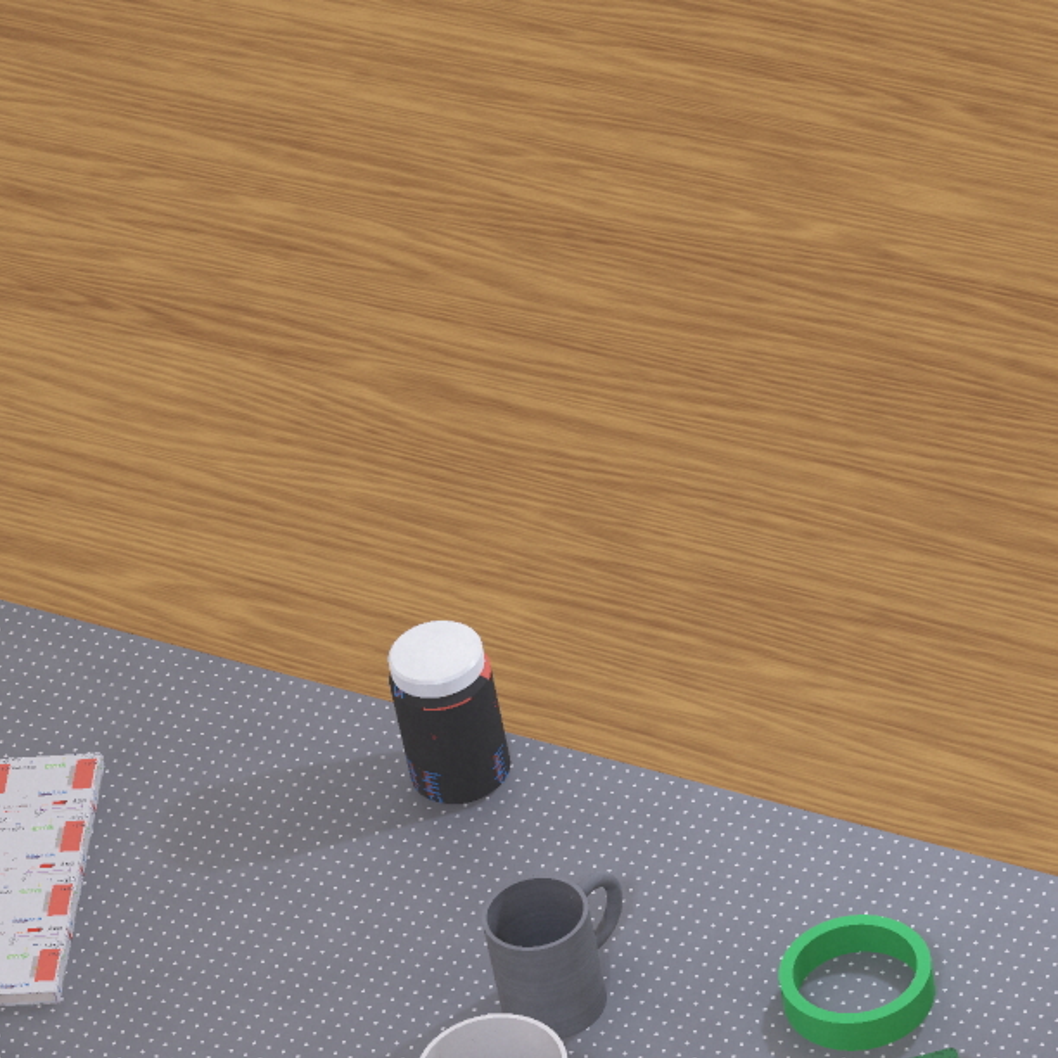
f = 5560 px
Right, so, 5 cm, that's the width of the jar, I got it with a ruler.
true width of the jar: 5 cm
